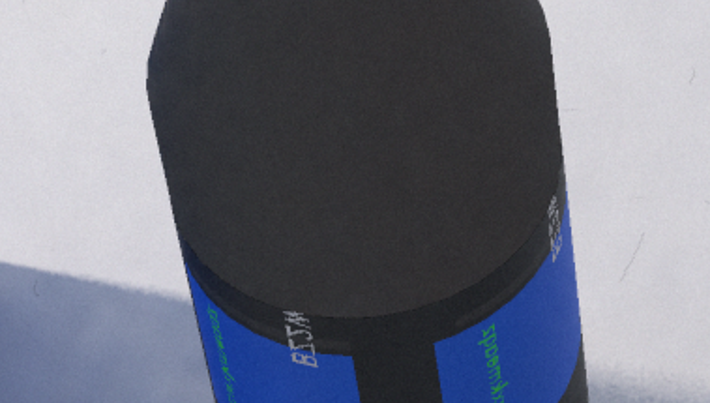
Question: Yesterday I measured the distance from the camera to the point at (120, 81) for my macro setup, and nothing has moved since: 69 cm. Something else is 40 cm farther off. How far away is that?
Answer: 109 cm.

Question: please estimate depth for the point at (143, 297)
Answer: 66.1 cm.

